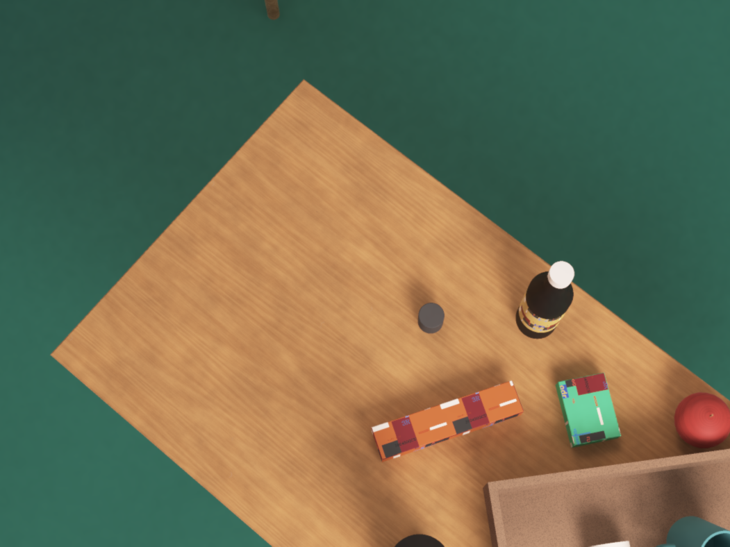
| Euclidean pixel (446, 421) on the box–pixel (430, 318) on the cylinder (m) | 0.15 |
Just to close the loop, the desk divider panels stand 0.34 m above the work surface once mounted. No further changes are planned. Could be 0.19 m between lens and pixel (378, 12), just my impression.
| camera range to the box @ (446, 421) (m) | 1.49 |
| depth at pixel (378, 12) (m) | 2.53 |
